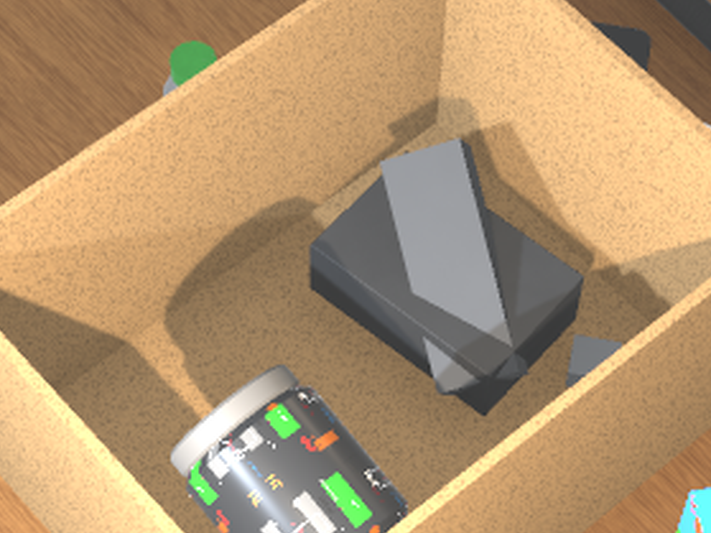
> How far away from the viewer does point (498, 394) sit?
1.44 metres
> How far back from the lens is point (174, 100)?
1.31 metres
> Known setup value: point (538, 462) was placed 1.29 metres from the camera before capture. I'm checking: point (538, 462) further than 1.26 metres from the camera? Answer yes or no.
yes
